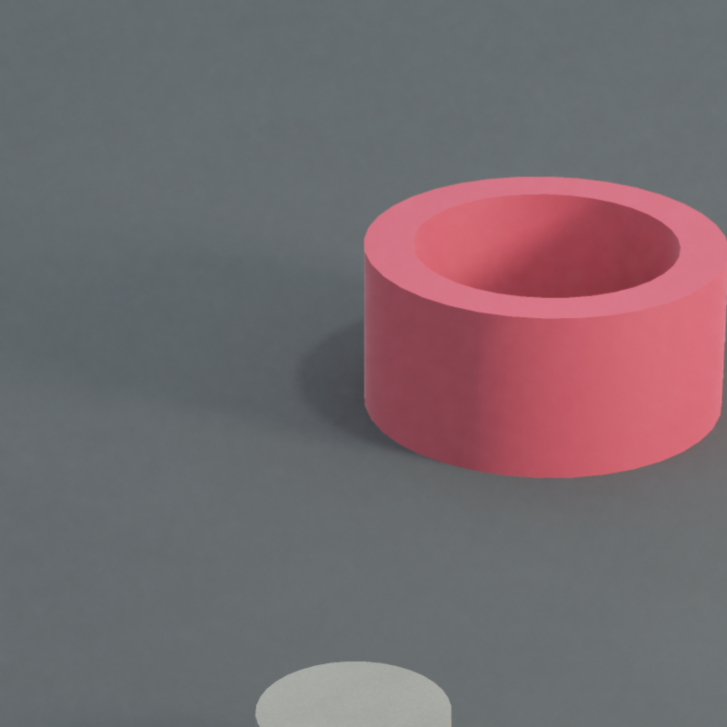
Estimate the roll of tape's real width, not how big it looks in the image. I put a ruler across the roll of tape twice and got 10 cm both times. 10 cm
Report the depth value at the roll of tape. About 89 cm
